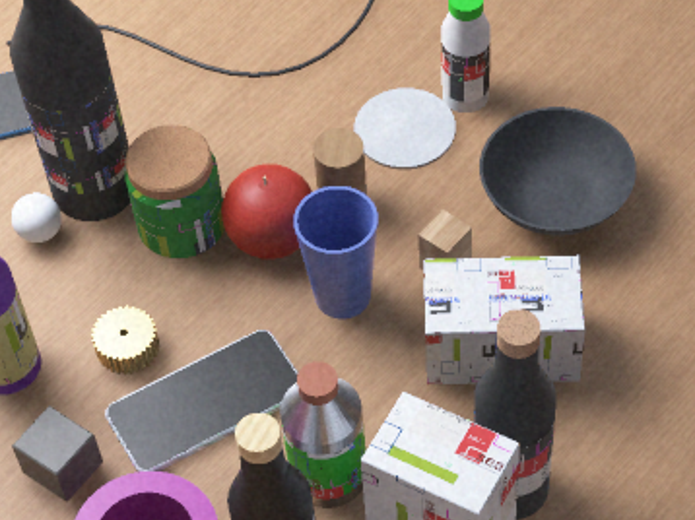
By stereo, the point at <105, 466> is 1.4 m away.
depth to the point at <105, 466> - 1.4 m
